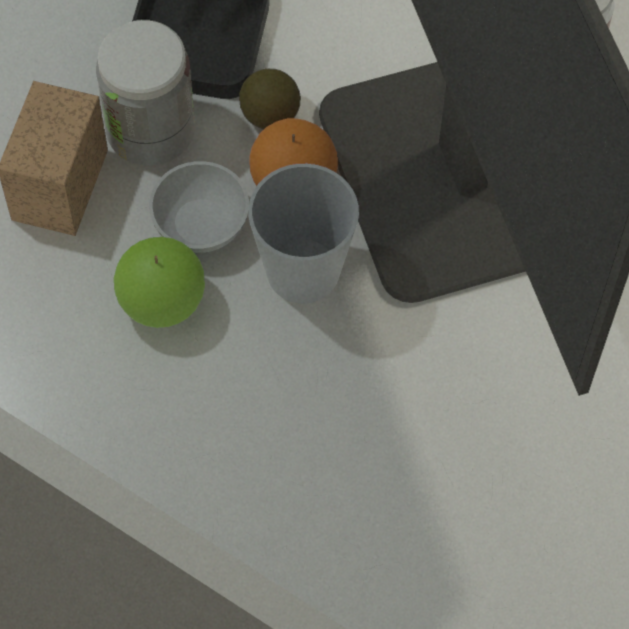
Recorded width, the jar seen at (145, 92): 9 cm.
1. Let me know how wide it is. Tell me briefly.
9 cm
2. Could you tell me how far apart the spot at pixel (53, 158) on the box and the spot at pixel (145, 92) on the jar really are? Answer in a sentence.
I get 11 cm.
